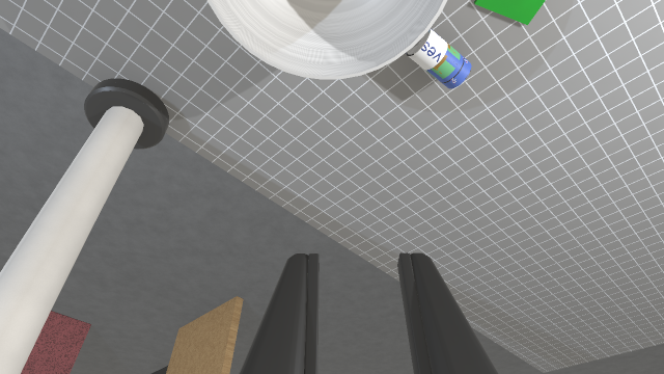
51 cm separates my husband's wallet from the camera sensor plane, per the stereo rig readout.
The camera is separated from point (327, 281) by 207 cm.
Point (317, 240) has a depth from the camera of 183 cm.
